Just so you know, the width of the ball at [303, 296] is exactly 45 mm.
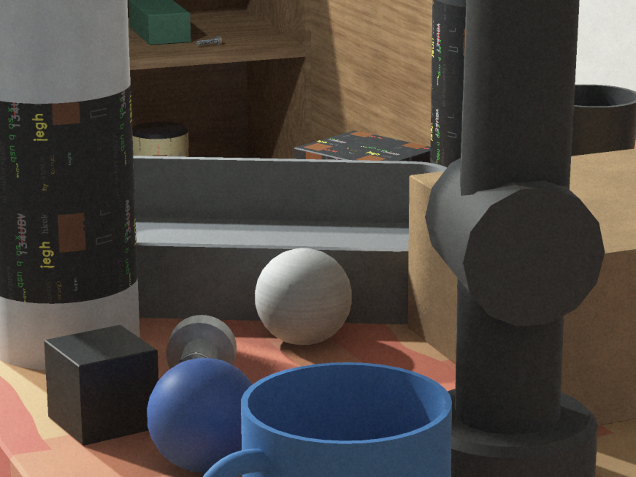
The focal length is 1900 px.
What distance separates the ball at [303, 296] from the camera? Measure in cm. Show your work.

Actual size ≈ 4.5 cm (given)
Opposite edges: (255, 296), (350, 296)
Apparent size = 350 - 255 = 95 px
Distance from the camera = focal length × actual size / apparent size = 1900 × 4.5 / 95 = 90.0 cm
